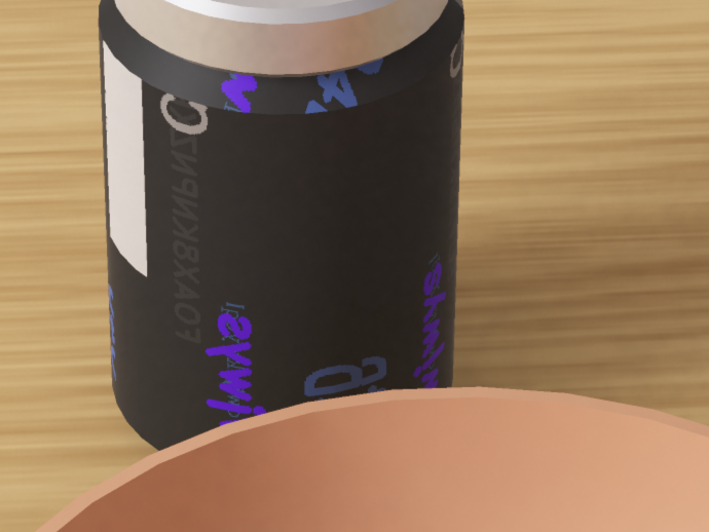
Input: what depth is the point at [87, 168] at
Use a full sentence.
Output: The z-distance from the camera to the point at [87, 168] is 81.1 cm.
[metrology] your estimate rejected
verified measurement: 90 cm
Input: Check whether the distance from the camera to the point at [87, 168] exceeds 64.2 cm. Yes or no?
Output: Yes
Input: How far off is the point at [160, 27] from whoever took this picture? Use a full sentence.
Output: The distance from the camera to the point at [160, 27] is 73.5 cm.
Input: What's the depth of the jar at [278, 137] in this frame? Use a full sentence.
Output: The depth at the jar at [278, 137] is 73.7 cm.
